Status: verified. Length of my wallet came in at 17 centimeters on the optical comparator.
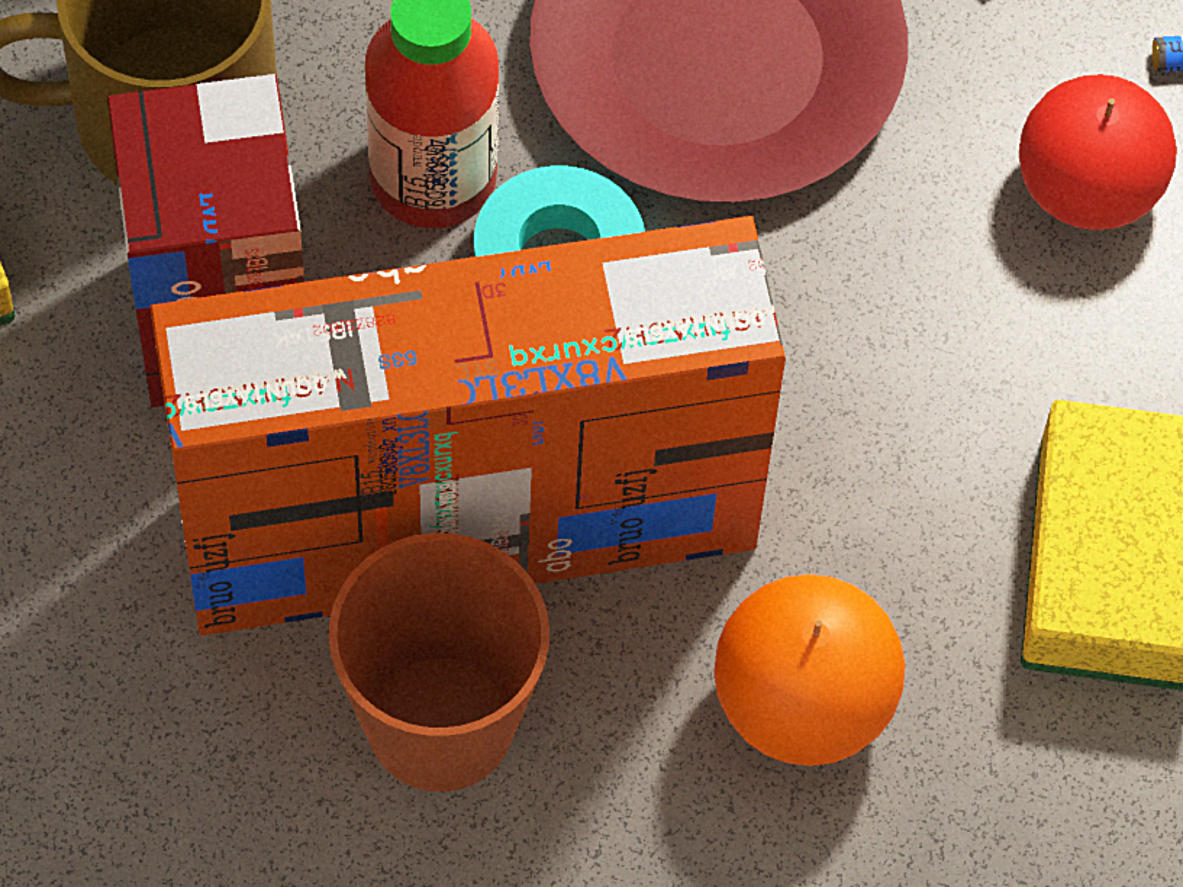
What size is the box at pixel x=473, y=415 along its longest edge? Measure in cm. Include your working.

Depth: about 136.6 cm
Opposite edges: (174, 470), (782, 379)
Size in the image = sqrt((782 - 174)^2 + (470 - 379)^2) = 615 px
Focal length: about 3970 px
Real size = depth * size in the image / focal length = 136.6 * 615 / 3970 = 21.2 cm
